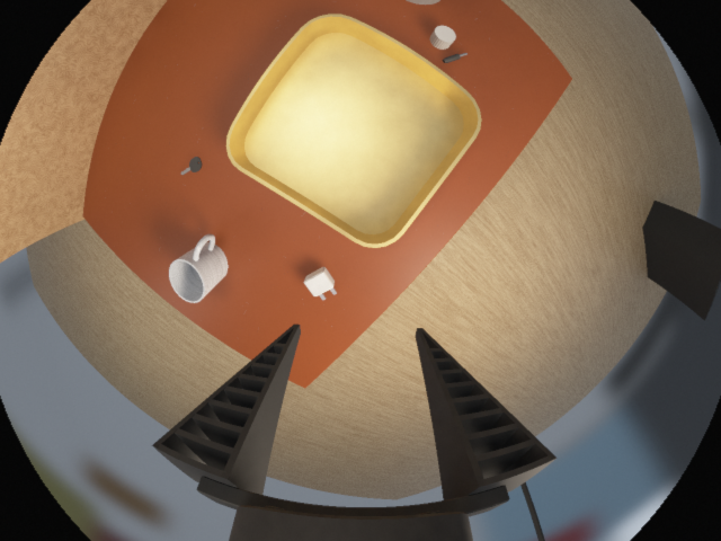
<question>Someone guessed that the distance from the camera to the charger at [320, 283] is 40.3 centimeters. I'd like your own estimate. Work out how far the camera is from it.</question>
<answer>37.2 centimeters</answer>
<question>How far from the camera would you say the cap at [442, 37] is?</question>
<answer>20.9 centimeters</answer>
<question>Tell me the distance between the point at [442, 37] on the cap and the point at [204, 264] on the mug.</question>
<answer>49.8 centimeters</answer>
